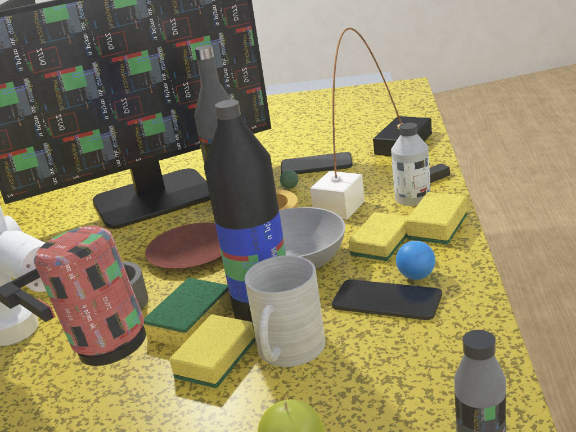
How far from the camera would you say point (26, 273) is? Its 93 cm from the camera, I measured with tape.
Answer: It's 93 cm away.
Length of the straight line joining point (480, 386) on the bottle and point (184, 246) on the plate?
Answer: I get 68 cm.
